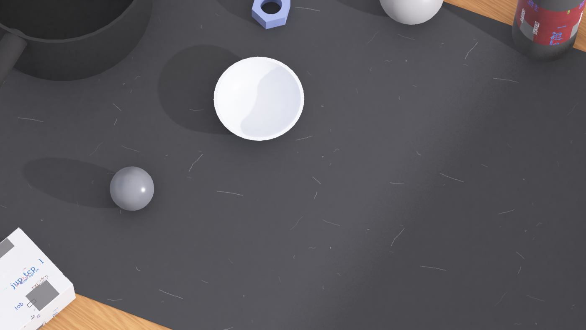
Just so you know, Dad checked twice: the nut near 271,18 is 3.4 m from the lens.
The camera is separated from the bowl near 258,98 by 3.4 m.
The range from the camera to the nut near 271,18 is 3.4 m.
